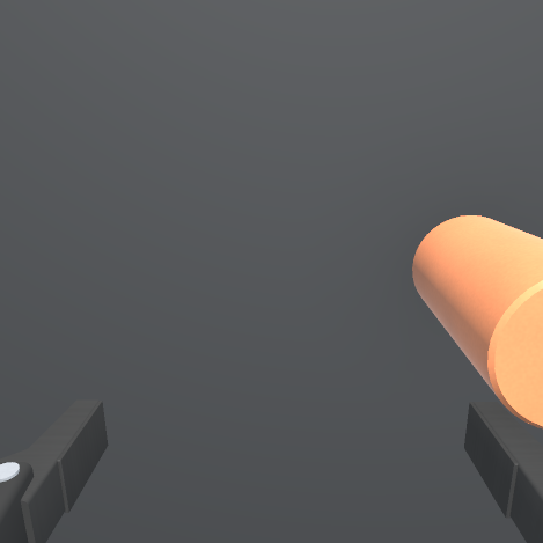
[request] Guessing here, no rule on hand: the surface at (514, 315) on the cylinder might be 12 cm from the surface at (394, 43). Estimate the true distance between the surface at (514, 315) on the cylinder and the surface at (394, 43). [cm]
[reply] 9.3 centimetres
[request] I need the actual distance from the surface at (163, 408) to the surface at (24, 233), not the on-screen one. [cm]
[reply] 8 centimetres
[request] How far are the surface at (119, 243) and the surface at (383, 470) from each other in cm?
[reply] 12.8 centimetres
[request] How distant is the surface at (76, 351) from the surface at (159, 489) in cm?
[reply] 6.5 centimetres
